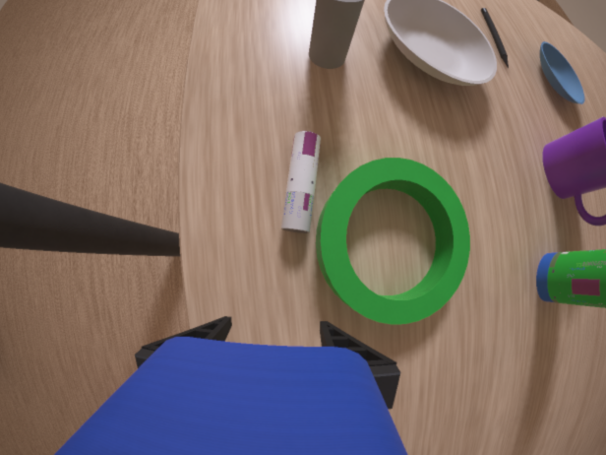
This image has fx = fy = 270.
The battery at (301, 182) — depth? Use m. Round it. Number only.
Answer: 0.16
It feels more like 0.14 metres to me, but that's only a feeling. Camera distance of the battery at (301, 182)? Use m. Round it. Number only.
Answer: 0.16
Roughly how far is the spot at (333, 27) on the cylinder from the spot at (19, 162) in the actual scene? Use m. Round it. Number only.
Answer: 2.09
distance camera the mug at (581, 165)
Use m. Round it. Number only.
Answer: 0.15
